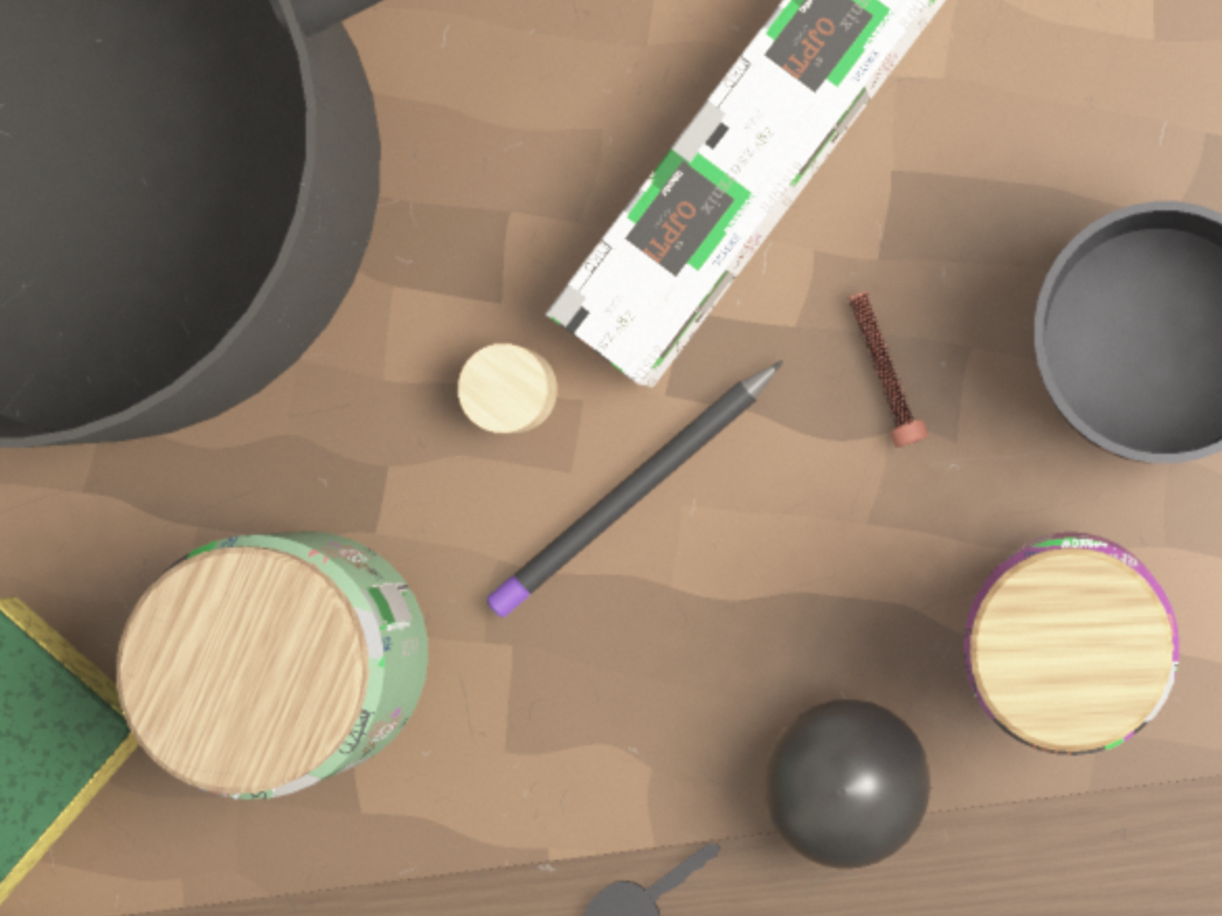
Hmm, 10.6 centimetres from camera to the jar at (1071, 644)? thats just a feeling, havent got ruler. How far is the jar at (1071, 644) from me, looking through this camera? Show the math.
Real span ≈ 6.6 cm
Edge pixels: (994, 721), (1146, 570)
Span in the image = sqrt((1146 - 994)^2 + (721 - 570)^2) = 214 px
Focal length ≈ 3360 px
Distance = focal length * real span / span in the image = 3360 * 6.6 / 214 = 103.6 cm
